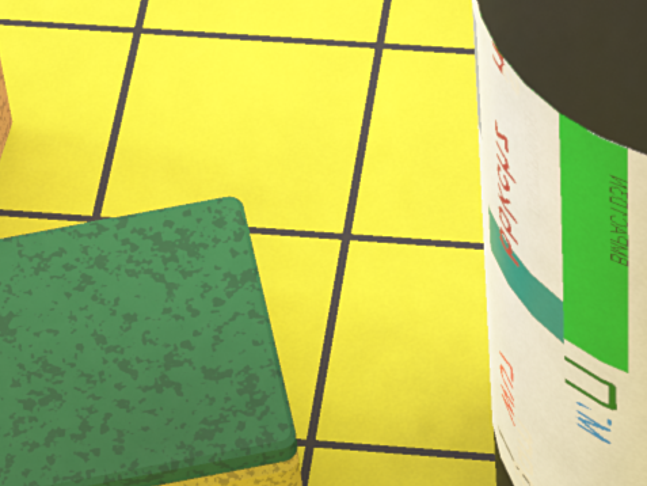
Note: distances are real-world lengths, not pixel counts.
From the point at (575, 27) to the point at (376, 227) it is 21 centimeters.
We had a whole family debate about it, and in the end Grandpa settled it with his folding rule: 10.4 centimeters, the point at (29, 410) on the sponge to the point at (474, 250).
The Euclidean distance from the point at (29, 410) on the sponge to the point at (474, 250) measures 10.4 centimeters.
